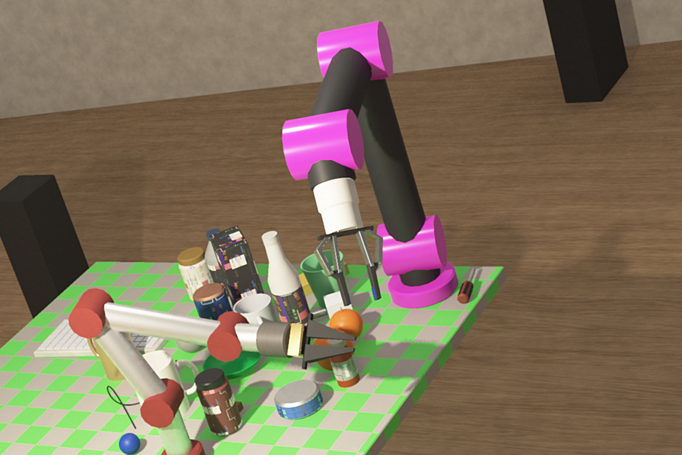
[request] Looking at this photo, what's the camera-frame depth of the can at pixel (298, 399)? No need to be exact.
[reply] 294 cm.
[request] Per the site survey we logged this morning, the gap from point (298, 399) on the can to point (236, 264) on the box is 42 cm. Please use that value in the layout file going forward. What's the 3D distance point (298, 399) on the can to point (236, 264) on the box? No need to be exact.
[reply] 42 cm.
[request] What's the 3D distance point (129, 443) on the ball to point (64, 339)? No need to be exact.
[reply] 54 cm.
